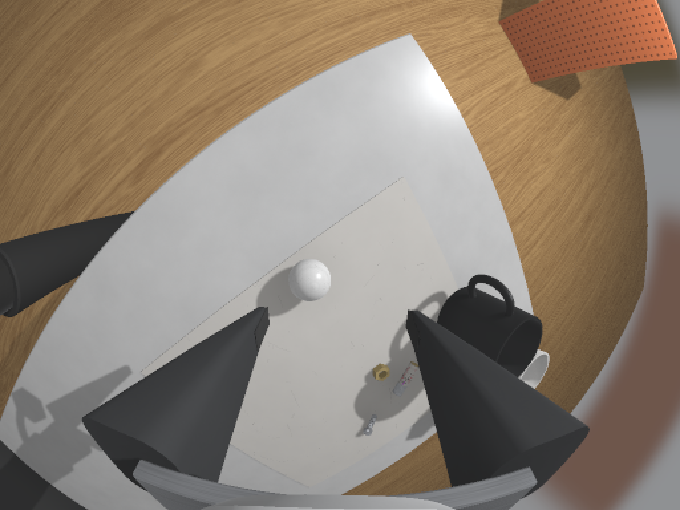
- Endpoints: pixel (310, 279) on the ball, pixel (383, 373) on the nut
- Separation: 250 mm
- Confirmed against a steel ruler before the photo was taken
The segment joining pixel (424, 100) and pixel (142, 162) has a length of 1370 mm.
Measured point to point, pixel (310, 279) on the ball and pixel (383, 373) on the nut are 250 mm apart.
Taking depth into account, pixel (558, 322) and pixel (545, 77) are 2592 mm apart.
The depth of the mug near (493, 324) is 363 mm.
